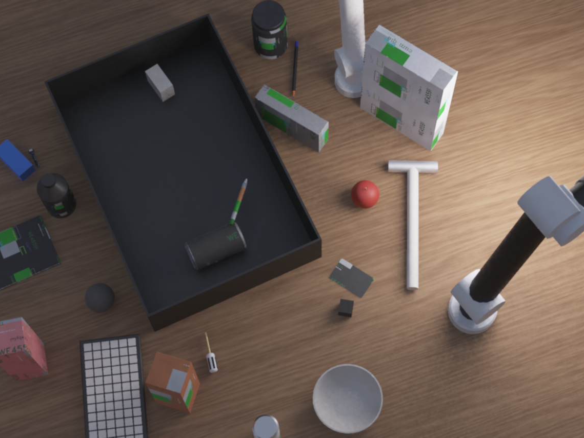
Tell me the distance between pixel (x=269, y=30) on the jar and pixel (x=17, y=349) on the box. 2.9 ft
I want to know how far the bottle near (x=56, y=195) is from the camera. 8.8 ft
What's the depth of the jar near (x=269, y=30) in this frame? 9.2 ft
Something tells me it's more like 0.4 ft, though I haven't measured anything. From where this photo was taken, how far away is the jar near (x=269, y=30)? 9.2 ft
